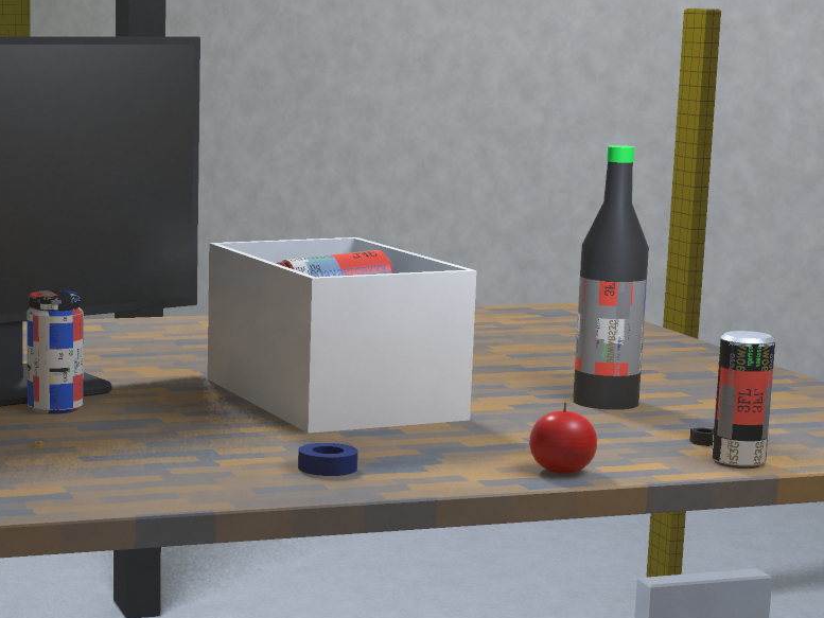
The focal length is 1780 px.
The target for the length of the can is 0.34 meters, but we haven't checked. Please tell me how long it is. 0.14 meters
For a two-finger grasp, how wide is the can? 0.05 meters
